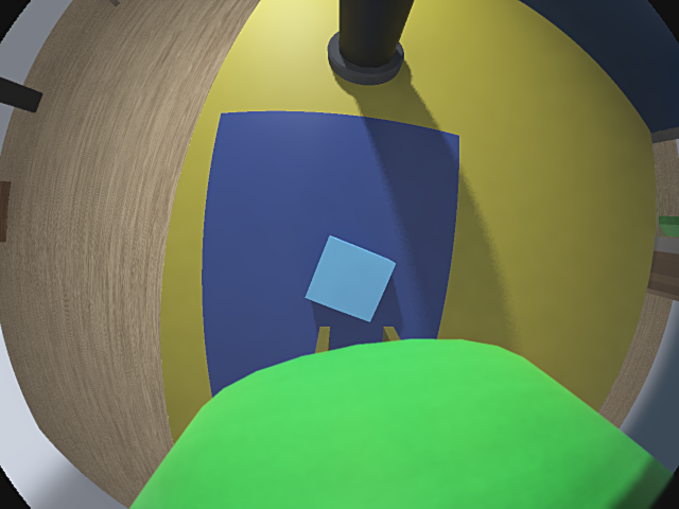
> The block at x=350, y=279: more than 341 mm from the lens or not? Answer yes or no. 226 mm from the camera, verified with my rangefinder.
No
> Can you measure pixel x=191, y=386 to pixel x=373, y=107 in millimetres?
432
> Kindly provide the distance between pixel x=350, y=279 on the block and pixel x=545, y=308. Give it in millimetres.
302
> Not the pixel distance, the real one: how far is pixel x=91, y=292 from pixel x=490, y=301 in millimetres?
1682
